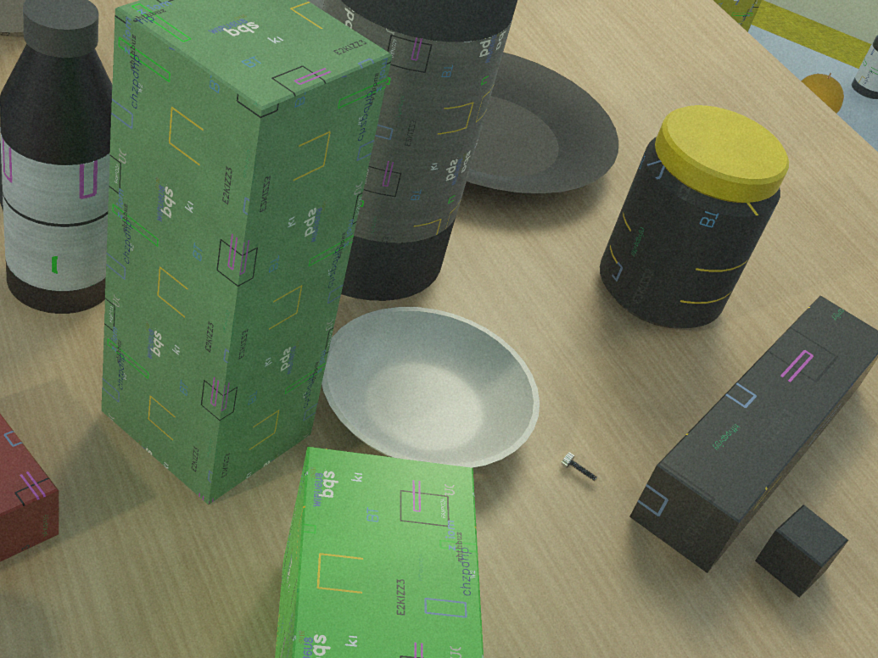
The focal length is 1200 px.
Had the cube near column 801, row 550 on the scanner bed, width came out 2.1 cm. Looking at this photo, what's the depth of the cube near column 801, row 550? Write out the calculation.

Physical size = 2.1 cm (given)
Opposite edges: (776, 529), (825, 570)
Size in the image = √((825 - 776)² + (570 - 529)²) = 64 px
Depth = focal length · physical size / size in the image = 1200 · 2.1 / 64 = 39.4 cm
